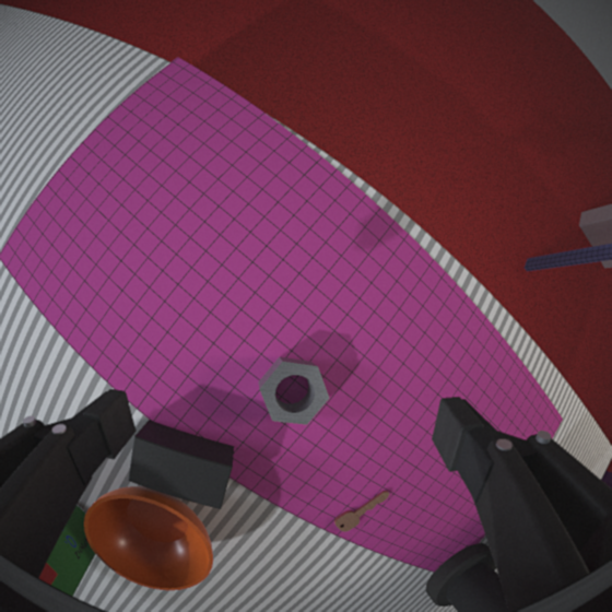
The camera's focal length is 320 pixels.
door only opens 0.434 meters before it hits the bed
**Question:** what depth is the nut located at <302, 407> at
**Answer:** ~0.197 meters

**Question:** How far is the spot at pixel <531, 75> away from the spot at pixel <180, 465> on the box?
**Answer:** ~2.783 meters

